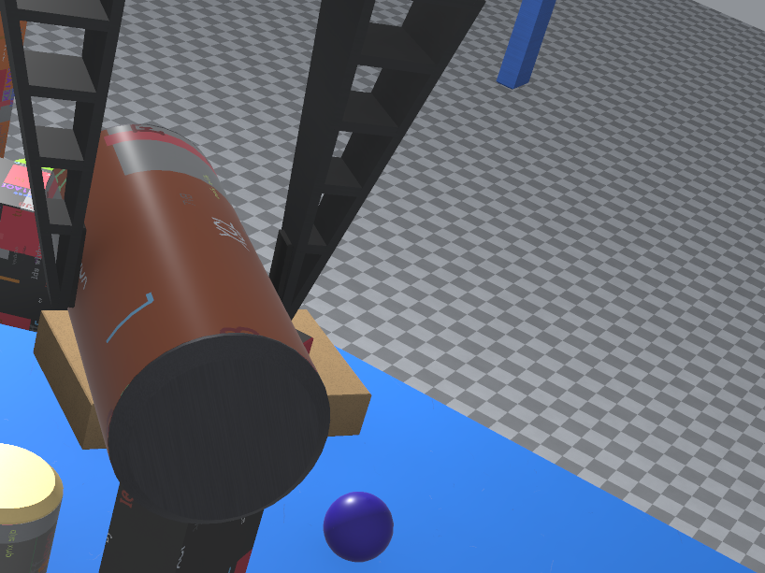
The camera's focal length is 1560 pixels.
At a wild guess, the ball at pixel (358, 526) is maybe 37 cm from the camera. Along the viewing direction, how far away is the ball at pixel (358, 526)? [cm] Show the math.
Real span ≈ 3.9 cm
Edges: (324, 527), (393, 527)
Span in the image = 393 − 324 = 69 px
Depth = focal length × real span ÷ span in the image = 1560 × 3.9 ÷ 69 = 88.2 cm
